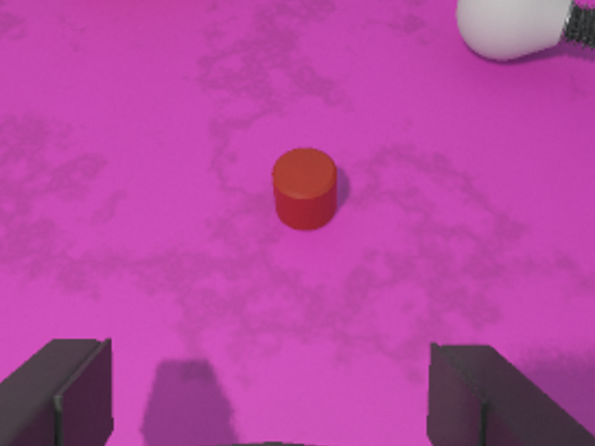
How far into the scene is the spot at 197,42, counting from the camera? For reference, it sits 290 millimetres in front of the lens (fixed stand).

I'll go with the given 290 millimetres.

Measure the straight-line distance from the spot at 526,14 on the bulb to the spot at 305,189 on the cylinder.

Straight line: 103 millimetres.

